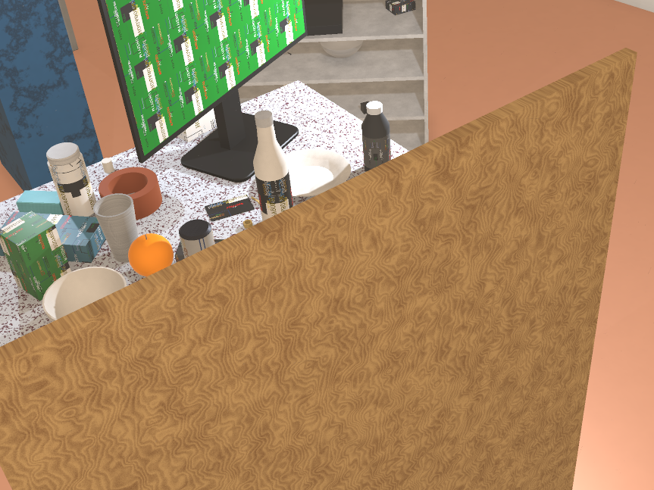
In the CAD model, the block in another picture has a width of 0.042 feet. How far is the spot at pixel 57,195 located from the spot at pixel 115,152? 6 feet
